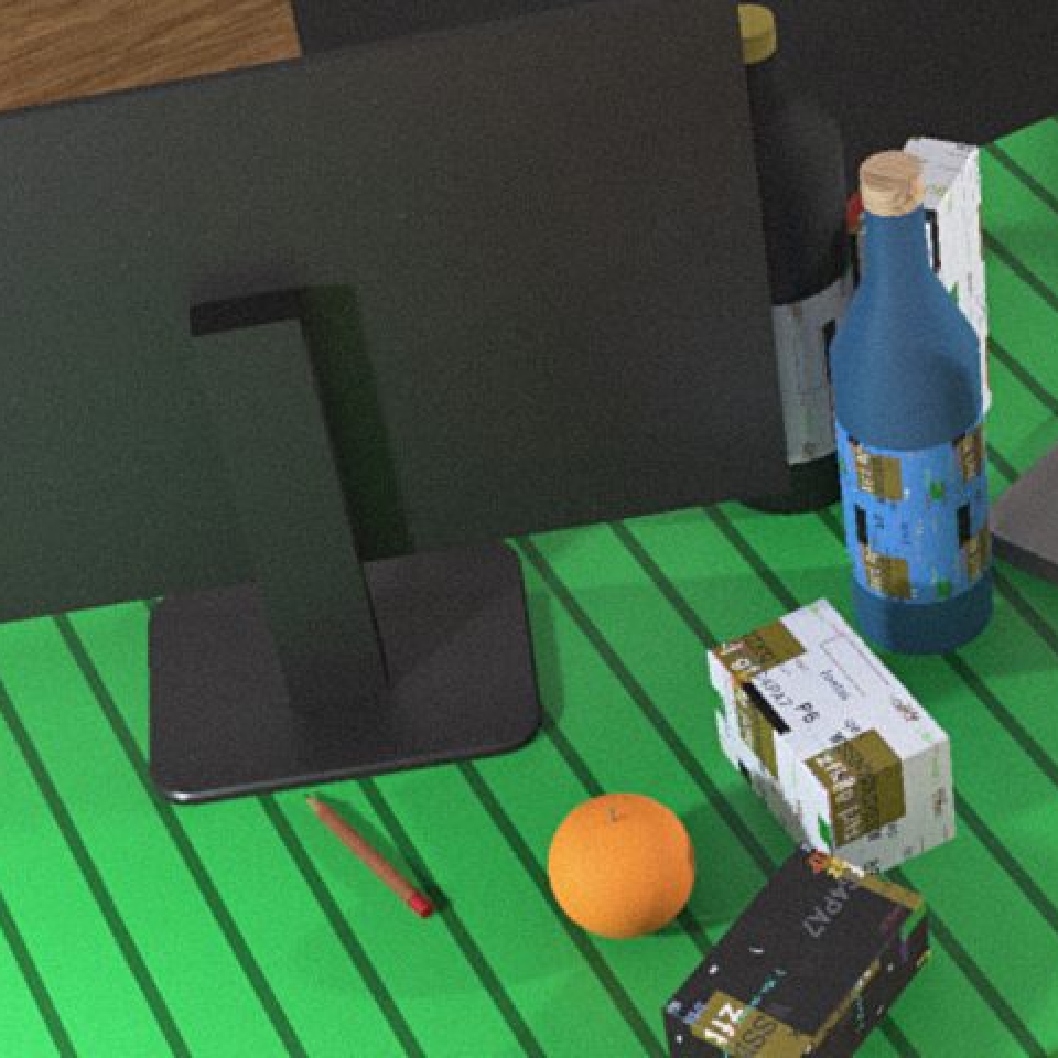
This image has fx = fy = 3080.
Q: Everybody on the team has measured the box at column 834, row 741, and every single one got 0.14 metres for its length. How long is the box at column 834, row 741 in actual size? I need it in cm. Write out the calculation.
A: Physical size ≈ 14.0 cm (given)
Answer: 14.0 cm
